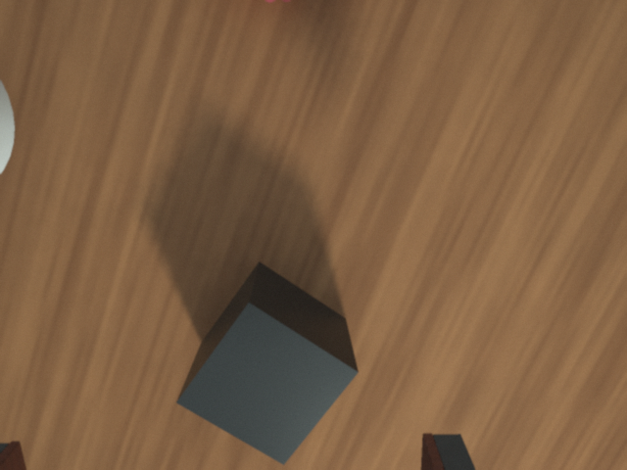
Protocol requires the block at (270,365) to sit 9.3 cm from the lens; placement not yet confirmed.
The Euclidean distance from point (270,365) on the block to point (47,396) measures 9.6 cm.
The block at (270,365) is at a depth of 13.5 cm.
